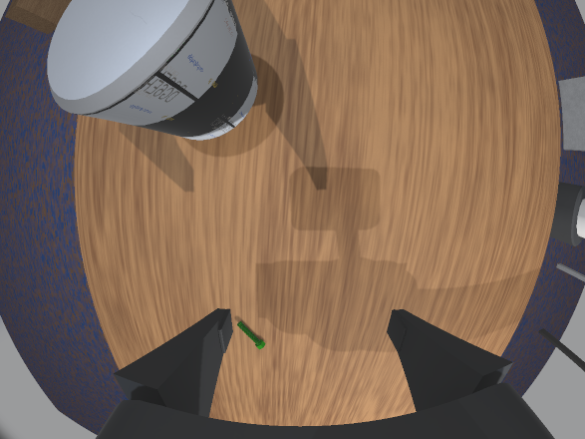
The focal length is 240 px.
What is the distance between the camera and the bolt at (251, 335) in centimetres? Measured from the camera, the bolt at (251, 335) is 17.9 cm away.
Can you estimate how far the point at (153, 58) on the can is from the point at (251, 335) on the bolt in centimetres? The Euclidean distance from the point at (251, 335) on the bolt to the point at (153, 58) on the can measures 19.4 cm.
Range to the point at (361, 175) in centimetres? Seen from the camera, the point at (361, 175) lies at a depth of 15.9 cm.
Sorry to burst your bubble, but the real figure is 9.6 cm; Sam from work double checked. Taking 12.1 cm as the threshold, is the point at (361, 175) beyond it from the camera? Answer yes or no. no
